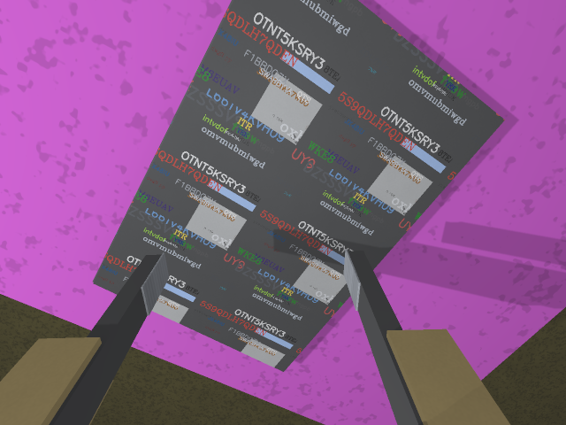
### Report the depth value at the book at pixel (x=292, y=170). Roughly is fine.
About 17 cm.

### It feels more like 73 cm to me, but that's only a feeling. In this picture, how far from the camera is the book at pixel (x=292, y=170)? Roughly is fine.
Roughly 17 cm.

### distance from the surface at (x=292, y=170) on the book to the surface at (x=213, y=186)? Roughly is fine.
I'd say 4 cm.

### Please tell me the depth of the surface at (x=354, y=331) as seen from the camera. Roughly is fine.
It's roughly 22 cm from the lens.

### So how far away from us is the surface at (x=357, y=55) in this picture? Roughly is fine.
The depth is 15 cm.

